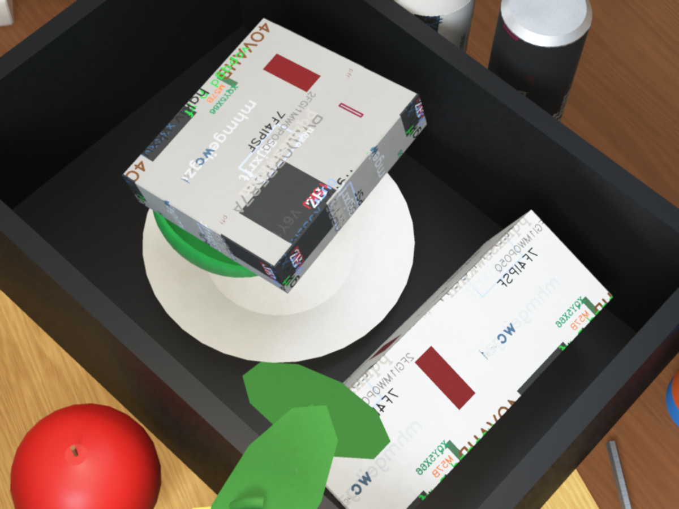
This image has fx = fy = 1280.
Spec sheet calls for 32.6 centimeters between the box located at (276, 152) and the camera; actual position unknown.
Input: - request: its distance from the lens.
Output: 71.3 centimeters.
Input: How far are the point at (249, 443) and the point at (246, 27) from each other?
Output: 36.5 centimeters.
